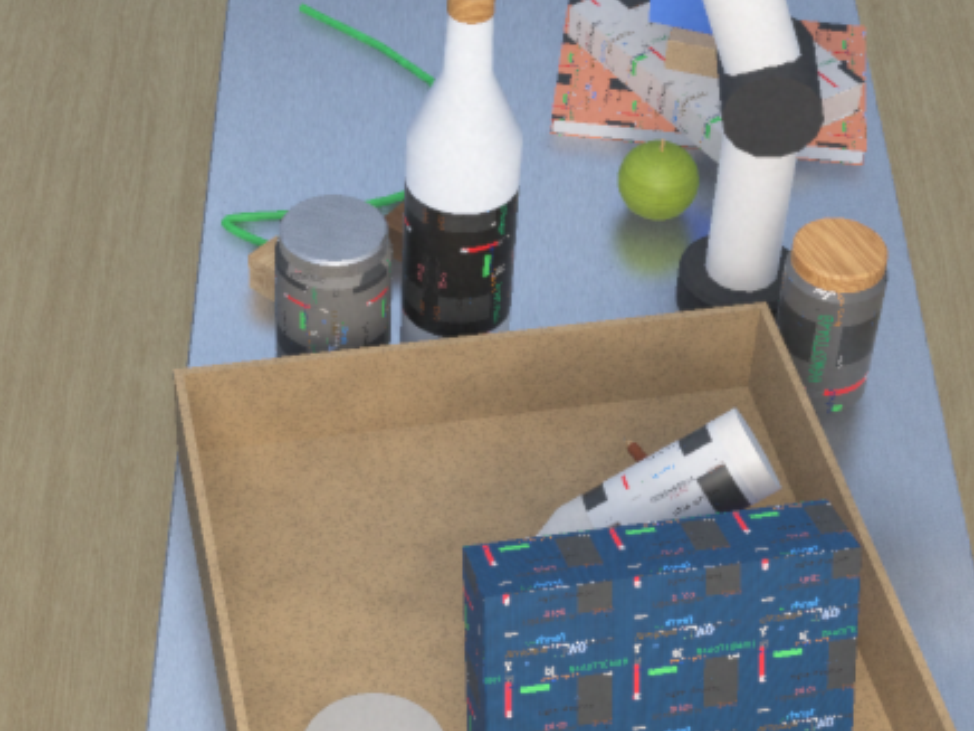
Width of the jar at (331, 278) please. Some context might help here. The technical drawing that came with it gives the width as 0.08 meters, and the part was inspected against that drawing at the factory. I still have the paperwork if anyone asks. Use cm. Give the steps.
Actual size ≈ 8.0 cm (given)
There's nothing to calculate: the width is 8.0 cm.
